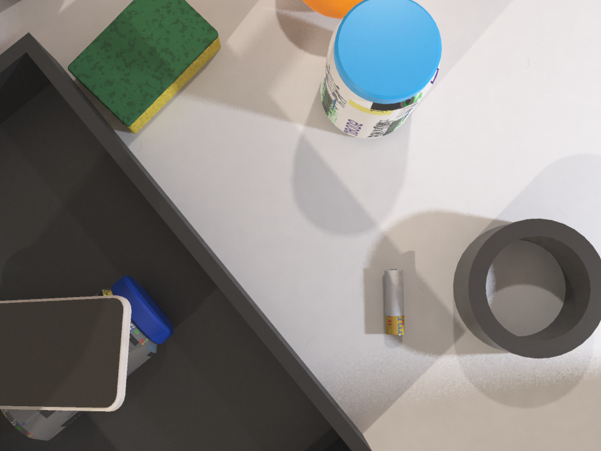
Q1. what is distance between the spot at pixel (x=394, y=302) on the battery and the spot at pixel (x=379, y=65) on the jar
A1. ~189 mm

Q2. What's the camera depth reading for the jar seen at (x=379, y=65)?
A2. I'd estimate 494 mm.

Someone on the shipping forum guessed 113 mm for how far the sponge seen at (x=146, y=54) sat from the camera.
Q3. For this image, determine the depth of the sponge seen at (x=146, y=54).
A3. Roughly 580 mm from the viewpoint.

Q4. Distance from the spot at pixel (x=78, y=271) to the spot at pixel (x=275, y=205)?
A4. The distance is about 163 mm.

